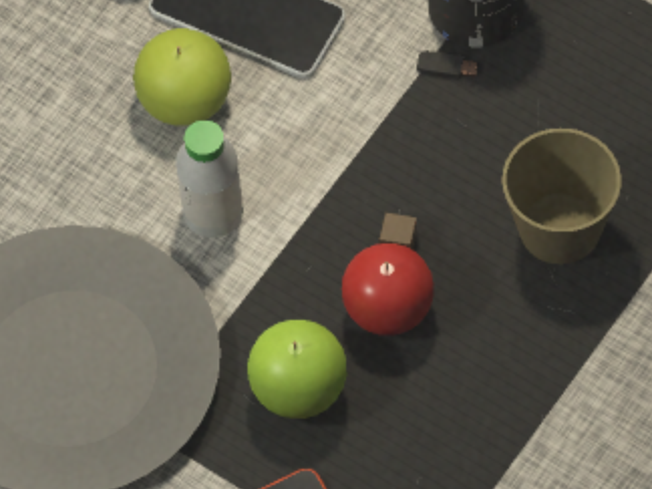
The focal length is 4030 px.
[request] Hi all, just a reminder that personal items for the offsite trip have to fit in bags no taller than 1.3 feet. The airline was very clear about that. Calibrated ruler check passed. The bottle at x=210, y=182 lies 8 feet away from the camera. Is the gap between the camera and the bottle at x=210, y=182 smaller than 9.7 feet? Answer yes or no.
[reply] yes
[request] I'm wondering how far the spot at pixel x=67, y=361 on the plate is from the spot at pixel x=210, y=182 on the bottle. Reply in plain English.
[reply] It comes to 0.5 feet.
